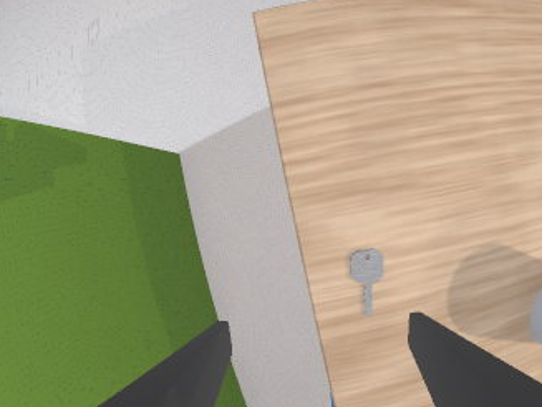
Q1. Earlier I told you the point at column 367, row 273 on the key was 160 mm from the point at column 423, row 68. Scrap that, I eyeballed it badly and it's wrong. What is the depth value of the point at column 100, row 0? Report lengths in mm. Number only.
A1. 944

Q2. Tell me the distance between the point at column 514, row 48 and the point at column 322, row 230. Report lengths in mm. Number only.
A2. 247

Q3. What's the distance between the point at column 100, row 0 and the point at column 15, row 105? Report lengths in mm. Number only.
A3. 497

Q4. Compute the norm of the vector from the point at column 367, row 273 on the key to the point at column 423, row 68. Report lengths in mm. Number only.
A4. 176

